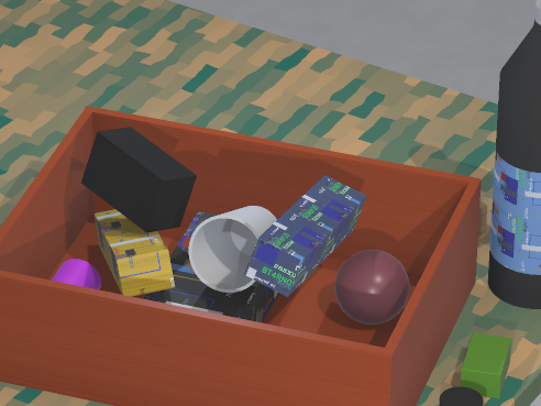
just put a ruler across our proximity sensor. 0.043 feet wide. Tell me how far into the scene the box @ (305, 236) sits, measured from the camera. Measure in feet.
9.8

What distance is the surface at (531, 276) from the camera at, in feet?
10.3

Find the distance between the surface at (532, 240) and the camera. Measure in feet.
10.2

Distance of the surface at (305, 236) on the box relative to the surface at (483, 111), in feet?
1.7

